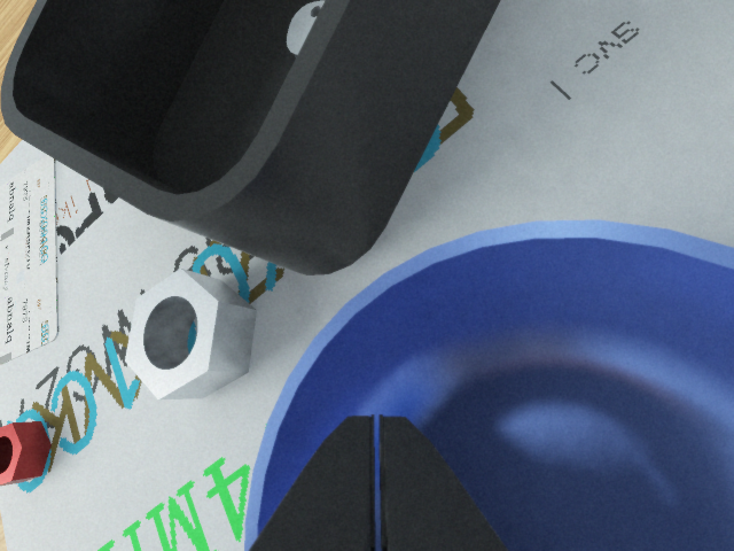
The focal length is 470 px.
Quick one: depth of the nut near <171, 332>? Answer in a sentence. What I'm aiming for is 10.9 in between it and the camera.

I'd estimate 5.8 in.

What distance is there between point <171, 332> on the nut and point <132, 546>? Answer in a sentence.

I'd say 2.6 in.

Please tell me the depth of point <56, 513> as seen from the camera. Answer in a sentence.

Its depth is about 6.3 in.

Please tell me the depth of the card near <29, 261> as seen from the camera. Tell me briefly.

7.8 in or so.

